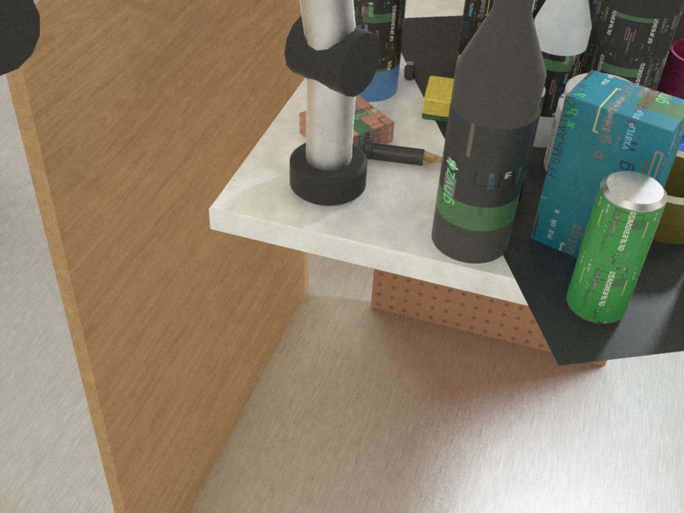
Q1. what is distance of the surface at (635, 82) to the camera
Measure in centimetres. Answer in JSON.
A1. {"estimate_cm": 91}

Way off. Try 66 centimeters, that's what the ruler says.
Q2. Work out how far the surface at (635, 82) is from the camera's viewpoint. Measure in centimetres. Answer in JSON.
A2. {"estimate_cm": 66}

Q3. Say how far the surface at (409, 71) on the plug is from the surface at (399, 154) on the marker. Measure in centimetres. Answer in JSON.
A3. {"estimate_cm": 14}

